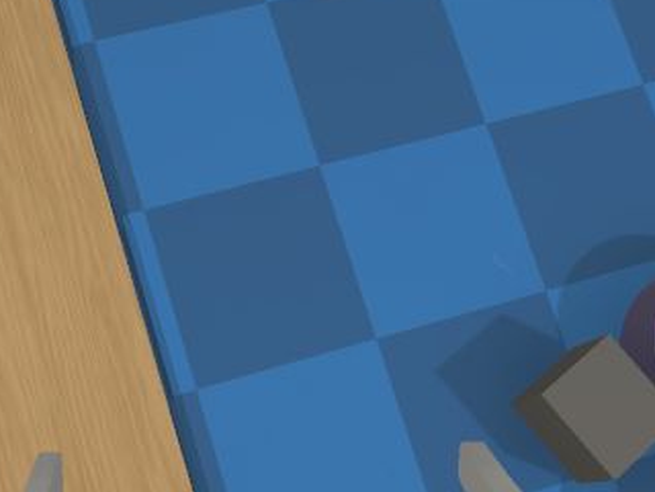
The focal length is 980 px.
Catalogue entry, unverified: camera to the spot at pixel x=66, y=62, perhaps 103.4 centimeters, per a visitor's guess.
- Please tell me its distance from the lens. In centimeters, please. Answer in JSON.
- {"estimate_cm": 93.4}
